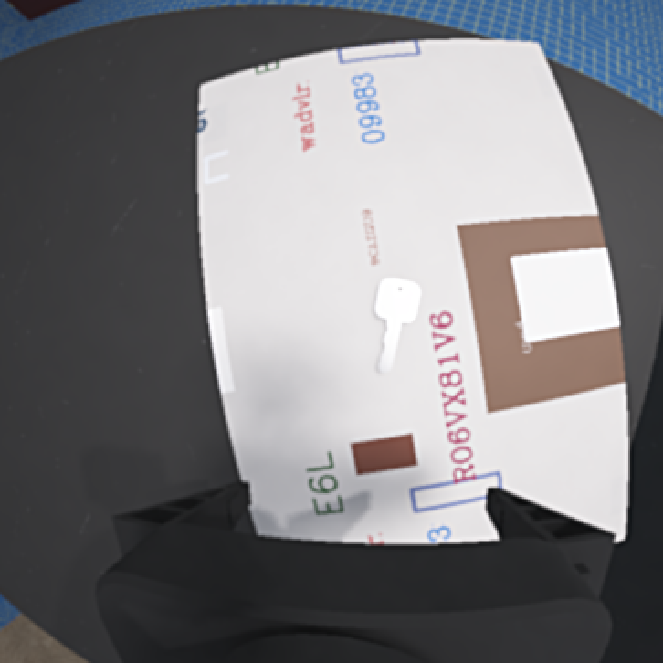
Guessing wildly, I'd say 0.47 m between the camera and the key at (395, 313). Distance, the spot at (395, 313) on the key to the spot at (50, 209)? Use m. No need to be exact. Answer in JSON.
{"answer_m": 0.32}
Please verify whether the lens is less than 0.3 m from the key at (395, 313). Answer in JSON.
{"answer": true}
